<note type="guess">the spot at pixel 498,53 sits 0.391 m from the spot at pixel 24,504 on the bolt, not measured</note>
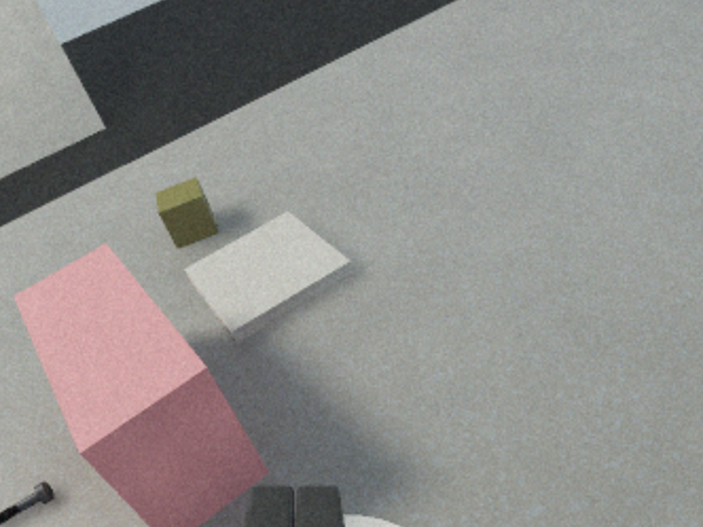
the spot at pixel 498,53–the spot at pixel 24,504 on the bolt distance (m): 0.475
